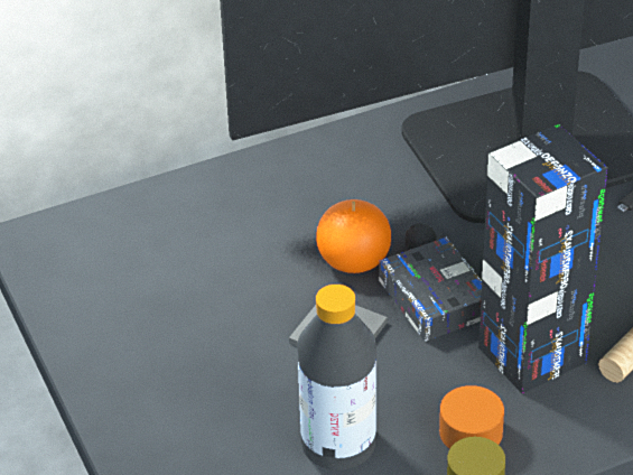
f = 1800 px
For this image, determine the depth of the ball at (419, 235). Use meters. 1.63 metres
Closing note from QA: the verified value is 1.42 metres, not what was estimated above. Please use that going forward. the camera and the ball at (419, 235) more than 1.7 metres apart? Nope
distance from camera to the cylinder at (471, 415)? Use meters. 1.28 metres
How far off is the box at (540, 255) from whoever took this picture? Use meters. 1.23 metres
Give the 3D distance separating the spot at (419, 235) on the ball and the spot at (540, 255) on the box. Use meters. 0.2 metres
